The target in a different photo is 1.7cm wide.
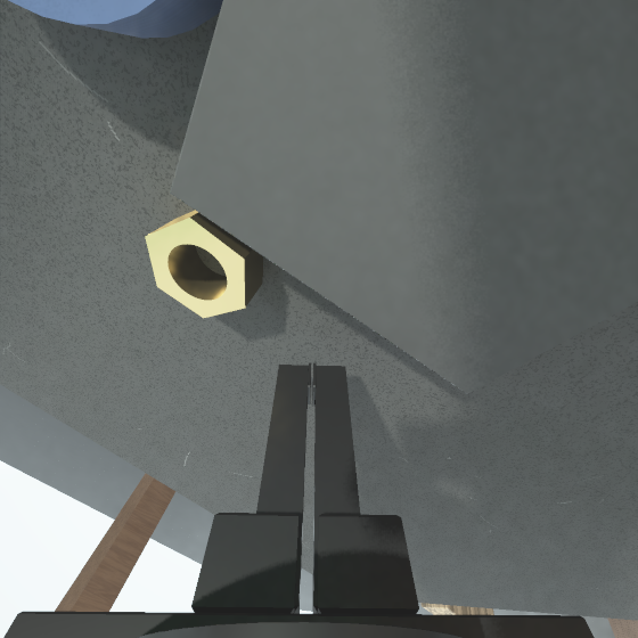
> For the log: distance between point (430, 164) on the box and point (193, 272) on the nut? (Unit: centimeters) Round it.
10cm
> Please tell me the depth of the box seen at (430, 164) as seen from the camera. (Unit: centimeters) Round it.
8cm
